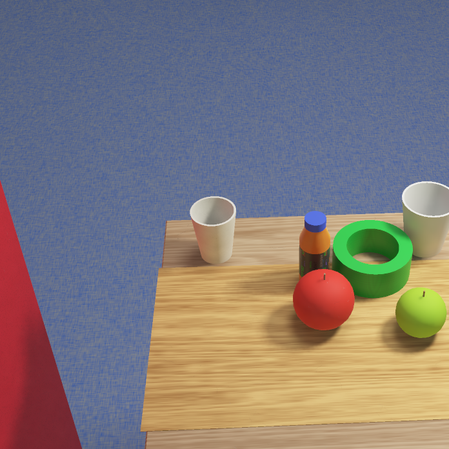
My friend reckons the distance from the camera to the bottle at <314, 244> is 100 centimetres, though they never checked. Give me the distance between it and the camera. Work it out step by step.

True size ≈ 4.2 cm
Edge pixels: (299, 245), (329, 245)
Size in pixels = 329 − 299 = 30 px
Focal length ≈ 810 px
Depth = focal length × true size ÷ size in pixels = 810 × 4.2 ÷ 30 = 113.4 cm
